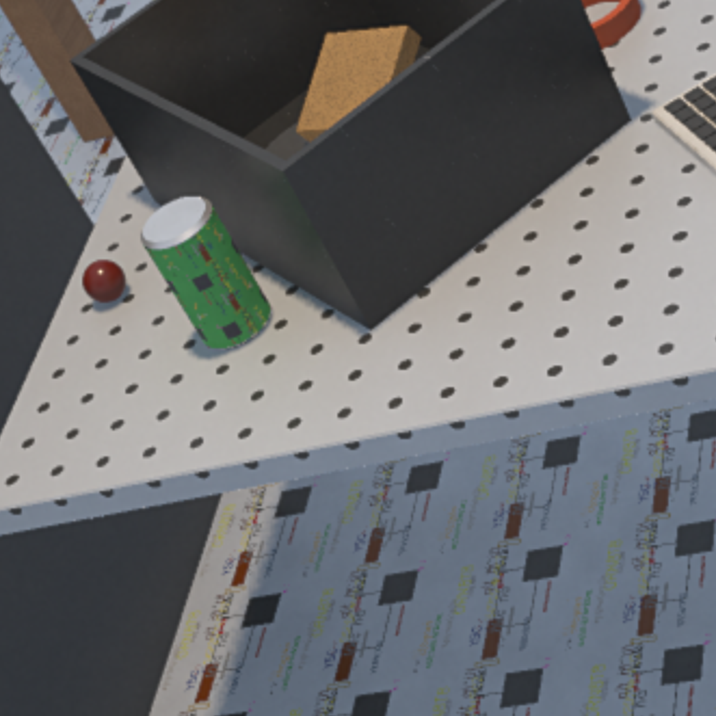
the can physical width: 0.06 m
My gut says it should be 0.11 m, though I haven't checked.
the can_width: 0.06 m
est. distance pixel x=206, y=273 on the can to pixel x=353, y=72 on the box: 0.27 m
